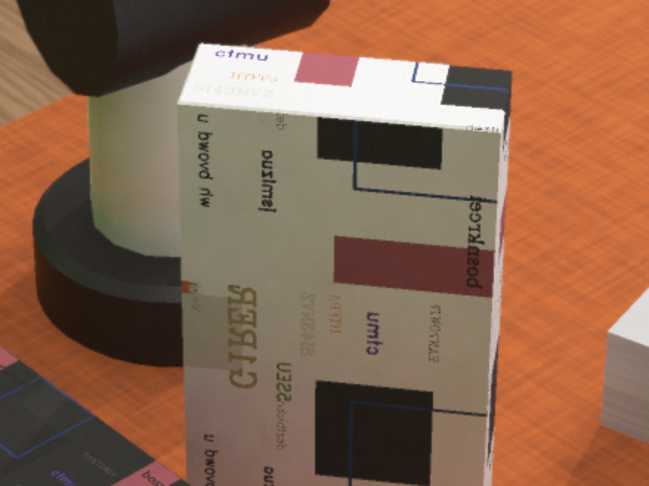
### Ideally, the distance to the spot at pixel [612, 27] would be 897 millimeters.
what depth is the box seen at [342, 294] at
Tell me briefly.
Looks like 869 millimeters.

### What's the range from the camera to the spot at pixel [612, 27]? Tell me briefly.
Depth: 1197 millimeters.

